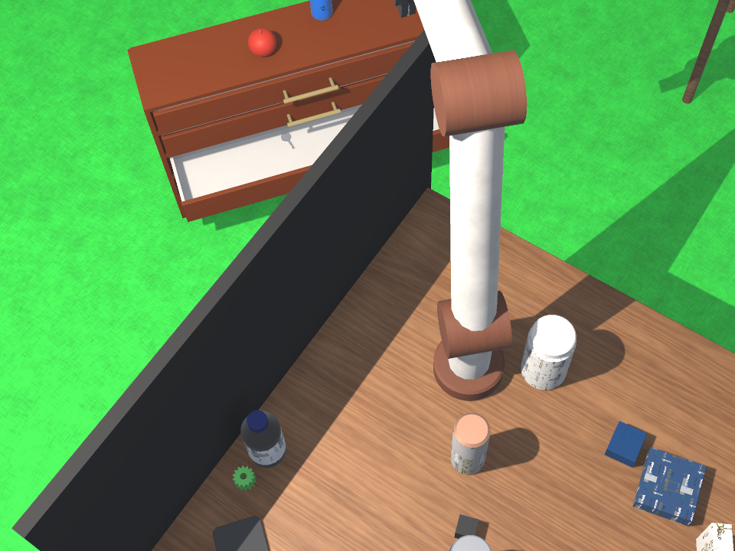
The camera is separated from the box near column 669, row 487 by 1.6 m.
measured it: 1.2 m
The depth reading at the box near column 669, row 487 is 1.2 m.
